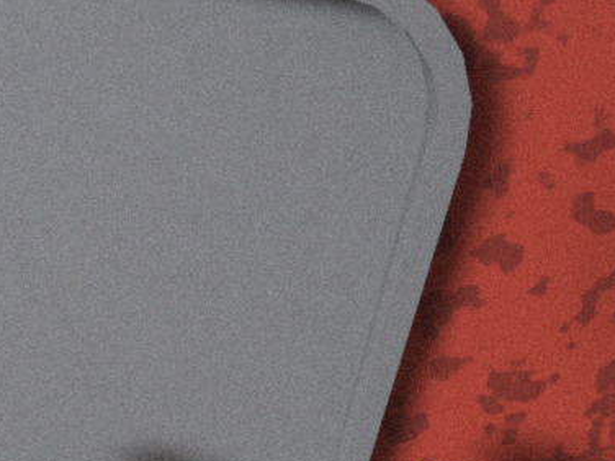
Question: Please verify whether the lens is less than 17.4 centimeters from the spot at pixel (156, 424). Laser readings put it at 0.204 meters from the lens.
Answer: no

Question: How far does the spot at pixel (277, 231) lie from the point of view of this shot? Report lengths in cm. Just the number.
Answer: 18.2

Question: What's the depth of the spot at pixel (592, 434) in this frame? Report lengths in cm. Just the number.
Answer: 22.5

